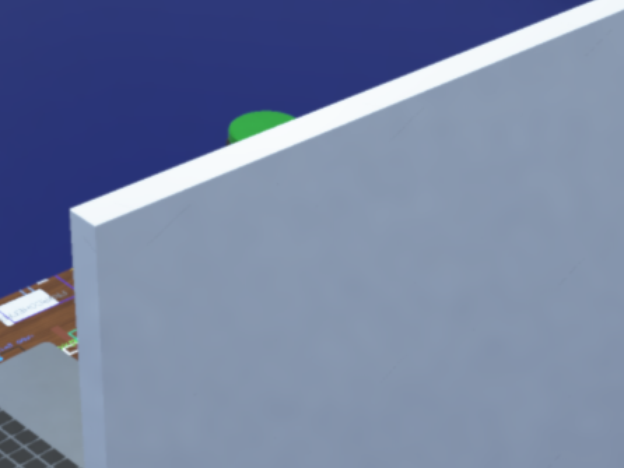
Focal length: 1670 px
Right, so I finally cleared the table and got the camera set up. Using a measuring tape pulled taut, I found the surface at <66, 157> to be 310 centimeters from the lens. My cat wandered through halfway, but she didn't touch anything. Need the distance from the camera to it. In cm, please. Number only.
310
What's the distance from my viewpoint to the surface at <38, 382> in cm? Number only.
136.1
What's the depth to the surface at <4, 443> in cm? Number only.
129.2
